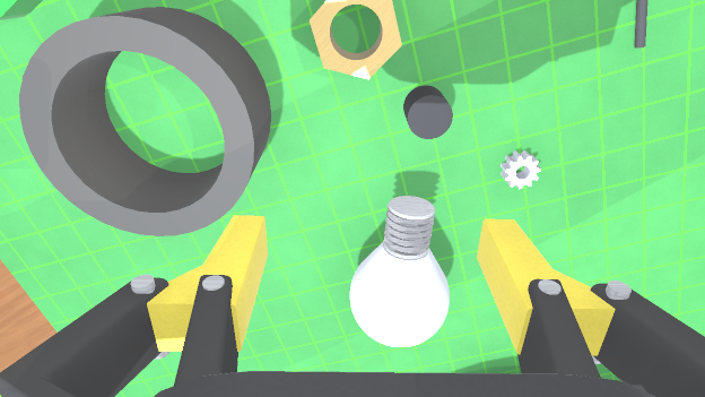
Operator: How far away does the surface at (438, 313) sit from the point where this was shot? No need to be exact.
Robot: That's 25 cm.
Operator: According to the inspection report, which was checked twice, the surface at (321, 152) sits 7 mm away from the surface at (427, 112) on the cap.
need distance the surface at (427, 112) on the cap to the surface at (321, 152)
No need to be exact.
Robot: Roughly 7 cm. The 7 mm figure must have the wrong number or unit.
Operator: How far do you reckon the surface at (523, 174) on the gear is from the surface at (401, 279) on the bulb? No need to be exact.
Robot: Just about 9 cm.
